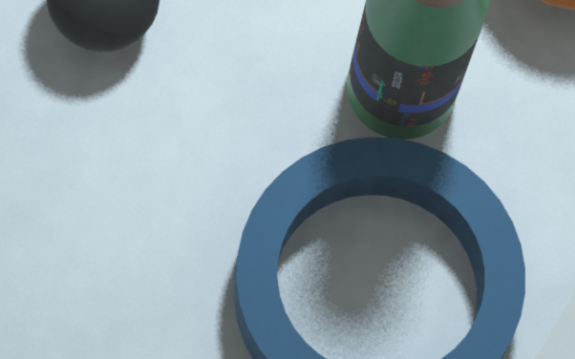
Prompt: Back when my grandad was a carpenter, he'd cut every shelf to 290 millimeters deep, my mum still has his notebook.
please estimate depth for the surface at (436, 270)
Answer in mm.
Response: 1055 millimeters.

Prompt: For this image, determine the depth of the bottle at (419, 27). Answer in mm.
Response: 970 millimeters.

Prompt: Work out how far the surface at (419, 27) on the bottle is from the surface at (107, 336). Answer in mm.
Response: 171 millimeters.

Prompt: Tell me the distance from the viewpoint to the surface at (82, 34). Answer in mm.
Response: 1044 millimeters.

